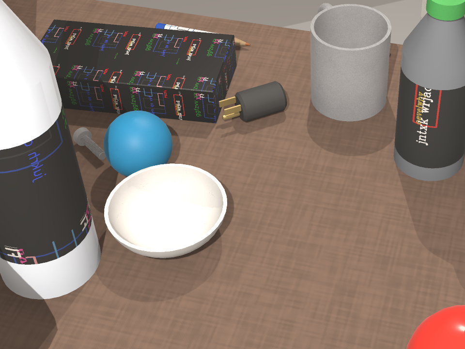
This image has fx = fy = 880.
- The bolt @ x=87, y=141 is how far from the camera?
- Depth: 76.4 centimetres.
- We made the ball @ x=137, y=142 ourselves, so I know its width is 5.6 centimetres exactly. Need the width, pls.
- The stated value is 5.6 centimetres.
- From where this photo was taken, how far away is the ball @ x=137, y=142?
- 72.2 centimetres from the camera.
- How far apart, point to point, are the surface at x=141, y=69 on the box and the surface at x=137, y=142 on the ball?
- Straight line: 11.4 centimetres.
